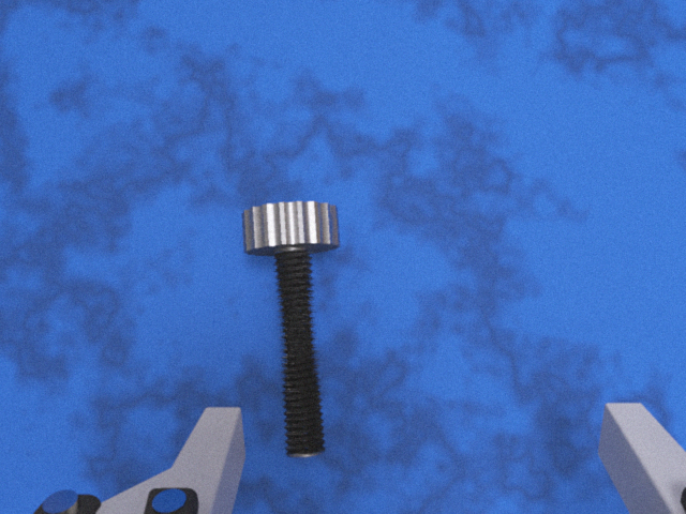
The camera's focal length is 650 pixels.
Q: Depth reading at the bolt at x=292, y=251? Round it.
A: about 5 inches
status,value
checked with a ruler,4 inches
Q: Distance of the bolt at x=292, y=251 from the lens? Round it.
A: 4 inches
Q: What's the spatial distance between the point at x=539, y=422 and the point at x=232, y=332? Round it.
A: about 2 inches
